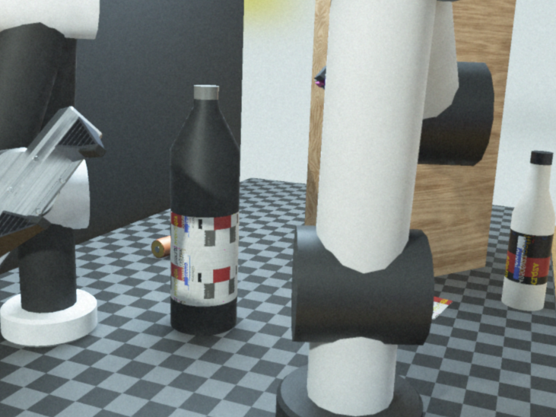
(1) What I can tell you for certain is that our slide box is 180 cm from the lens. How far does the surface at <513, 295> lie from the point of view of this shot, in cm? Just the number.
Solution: 93
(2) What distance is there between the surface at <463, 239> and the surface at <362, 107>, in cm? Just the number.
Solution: 65.1
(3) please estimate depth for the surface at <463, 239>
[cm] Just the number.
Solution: 107.5
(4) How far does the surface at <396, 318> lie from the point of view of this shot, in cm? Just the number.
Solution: 53.8
